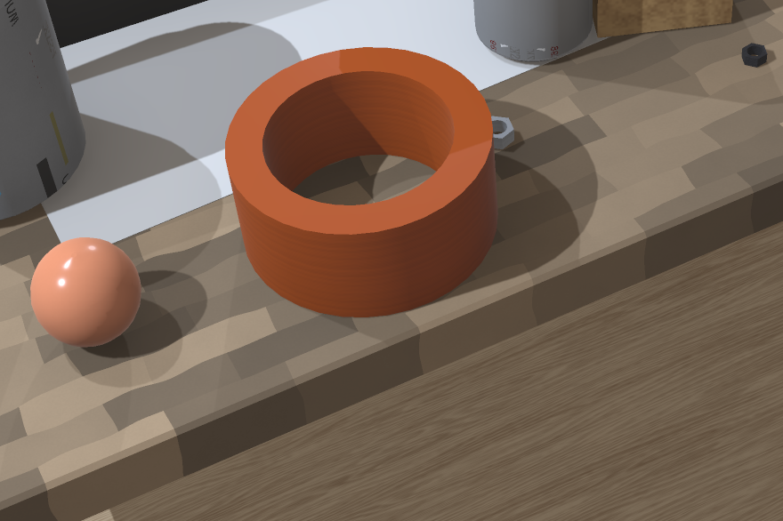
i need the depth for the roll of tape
The range from the camera to the roll of tape is 61.1 cm.

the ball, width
The ball measures 4.2 cm across.

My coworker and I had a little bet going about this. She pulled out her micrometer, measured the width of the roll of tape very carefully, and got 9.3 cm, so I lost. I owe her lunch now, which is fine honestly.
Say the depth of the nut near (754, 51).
The nut near (754, 51) has a depth from the camera of 66.2 cm.

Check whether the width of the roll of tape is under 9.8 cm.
Yep

